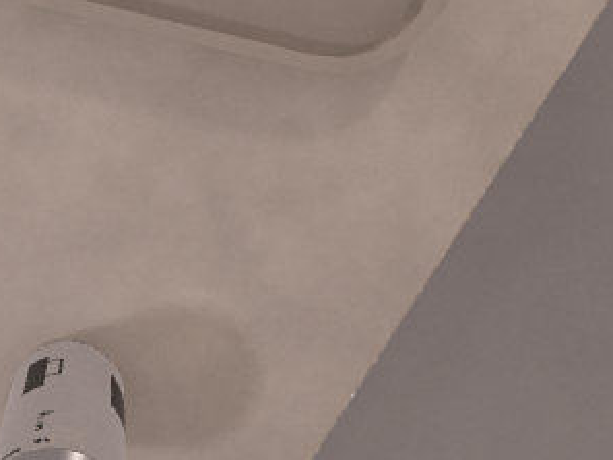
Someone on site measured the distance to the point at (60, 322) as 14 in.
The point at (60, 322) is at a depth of 14 in.
